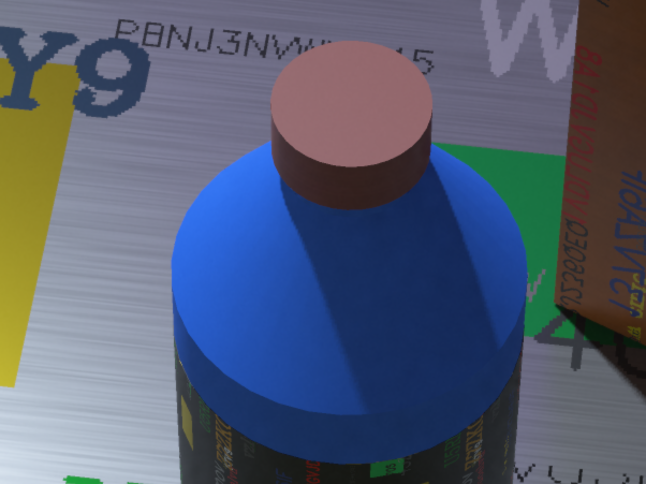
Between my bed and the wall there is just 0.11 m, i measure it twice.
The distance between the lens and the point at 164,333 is 0.91 m.
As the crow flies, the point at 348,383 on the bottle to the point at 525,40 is 0.23 m.
